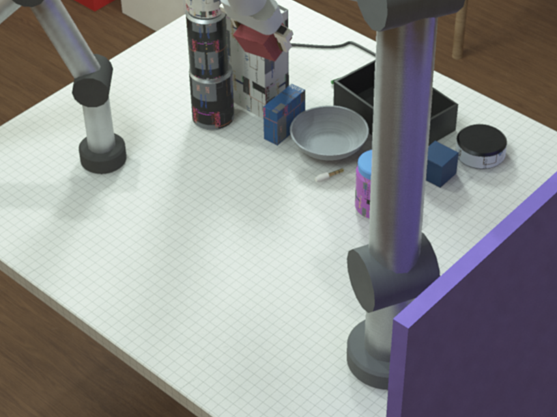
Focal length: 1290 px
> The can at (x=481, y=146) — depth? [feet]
About 7 feet
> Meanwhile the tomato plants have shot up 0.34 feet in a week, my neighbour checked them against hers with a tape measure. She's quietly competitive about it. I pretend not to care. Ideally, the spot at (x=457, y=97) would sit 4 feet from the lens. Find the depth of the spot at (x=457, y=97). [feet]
About 8 feet
